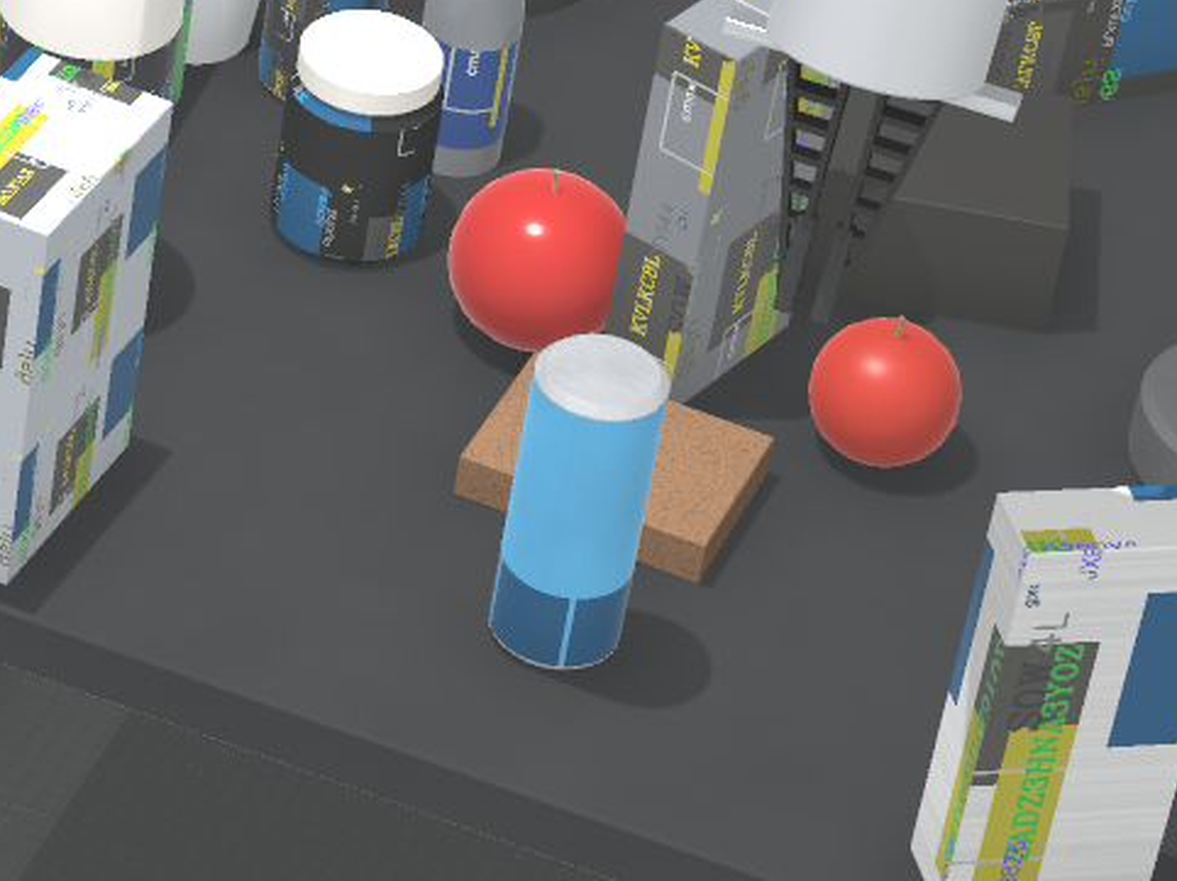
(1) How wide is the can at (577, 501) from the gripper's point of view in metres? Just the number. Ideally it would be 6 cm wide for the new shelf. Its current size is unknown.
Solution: 0.05
